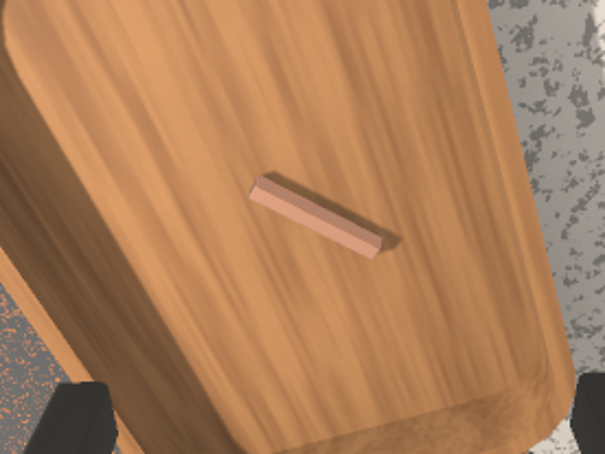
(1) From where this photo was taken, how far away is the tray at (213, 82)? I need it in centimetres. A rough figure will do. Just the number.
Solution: 22
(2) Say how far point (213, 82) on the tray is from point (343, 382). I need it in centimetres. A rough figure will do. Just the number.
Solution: 12
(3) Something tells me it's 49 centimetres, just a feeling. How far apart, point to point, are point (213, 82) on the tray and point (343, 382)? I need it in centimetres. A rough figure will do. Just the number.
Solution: 12
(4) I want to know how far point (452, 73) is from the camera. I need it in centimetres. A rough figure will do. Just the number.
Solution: 21
